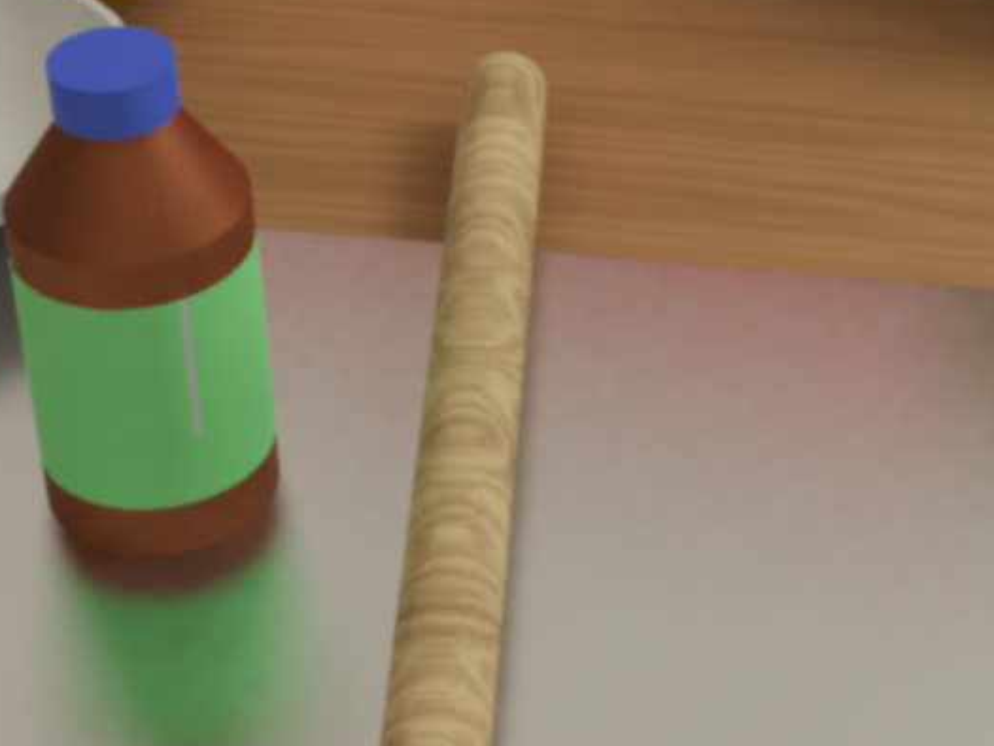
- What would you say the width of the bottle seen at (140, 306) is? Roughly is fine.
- 6 centimetres
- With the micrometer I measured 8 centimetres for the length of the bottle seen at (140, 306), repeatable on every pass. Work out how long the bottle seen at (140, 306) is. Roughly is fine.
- 8 centimetres
